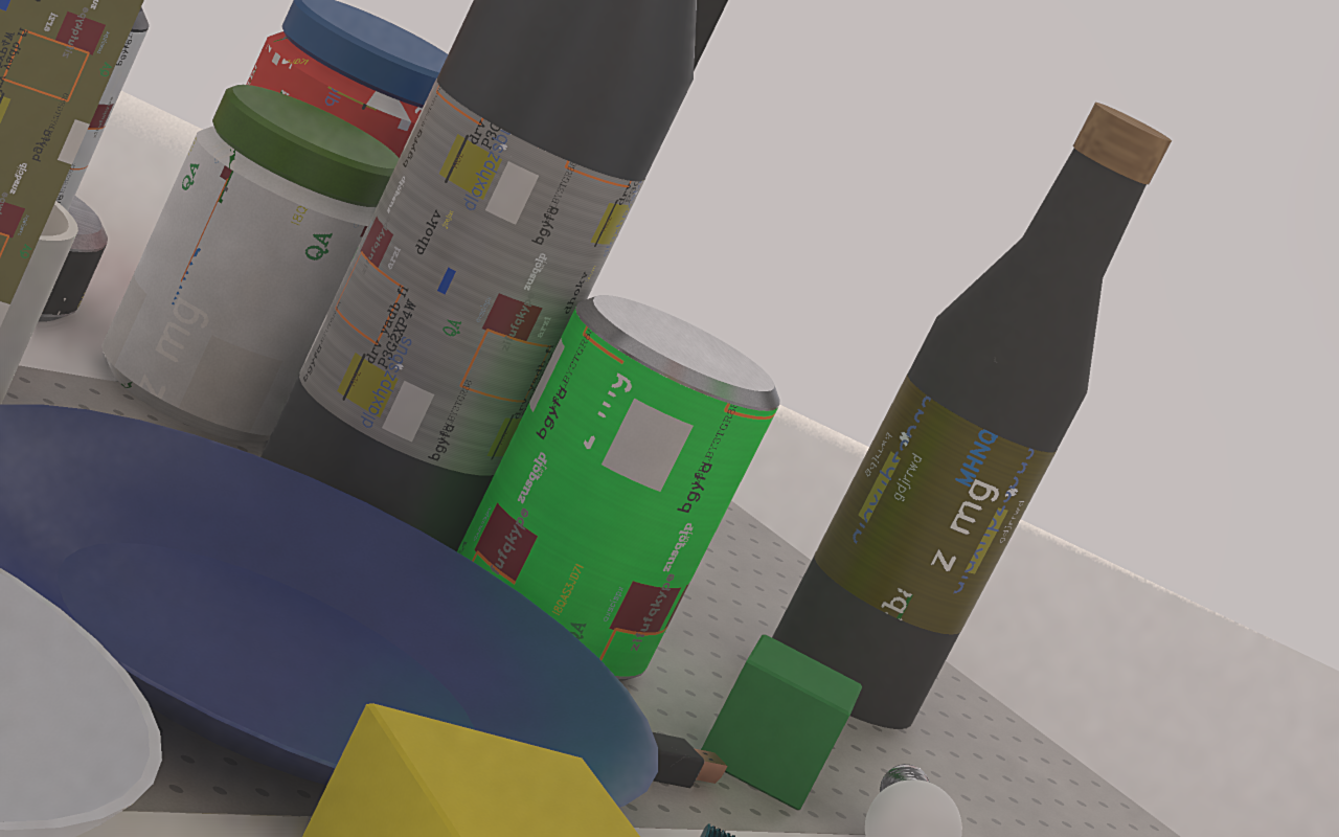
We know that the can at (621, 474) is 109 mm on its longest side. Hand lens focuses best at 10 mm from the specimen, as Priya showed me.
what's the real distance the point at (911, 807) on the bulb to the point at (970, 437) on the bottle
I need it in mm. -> 169
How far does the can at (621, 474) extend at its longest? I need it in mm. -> 109
